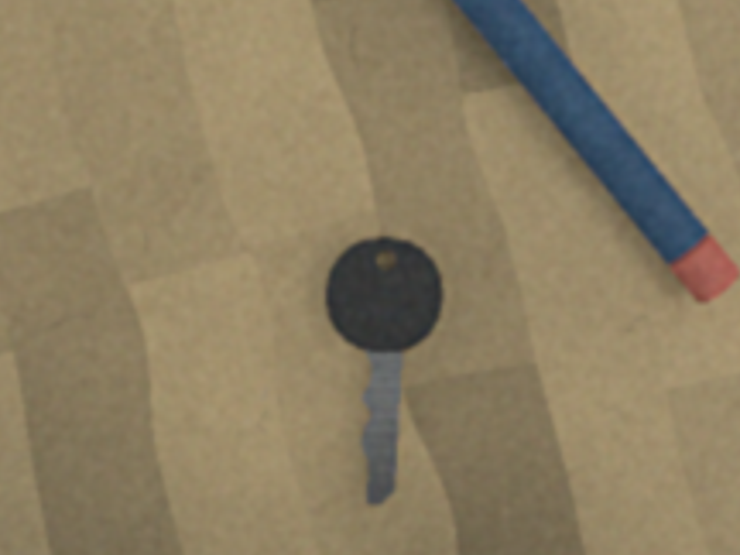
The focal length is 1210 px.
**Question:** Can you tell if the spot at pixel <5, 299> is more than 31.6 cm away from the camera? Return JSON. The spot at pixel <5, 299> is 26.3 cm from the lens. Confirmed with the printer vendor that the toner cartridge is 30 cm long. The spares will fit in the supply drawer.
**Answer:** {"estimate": false}

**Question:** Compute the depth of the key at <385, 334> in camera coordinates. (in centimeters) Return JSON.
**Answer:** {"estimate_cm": 25.6}

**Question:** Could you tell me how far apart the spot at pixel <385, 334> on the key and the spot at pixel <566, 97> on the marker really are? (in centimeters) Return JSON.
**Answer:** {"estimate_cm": 6.2}

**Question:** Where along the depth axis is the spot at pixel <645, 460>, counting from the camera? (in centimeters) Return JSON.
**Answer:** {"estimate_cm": 25.7}

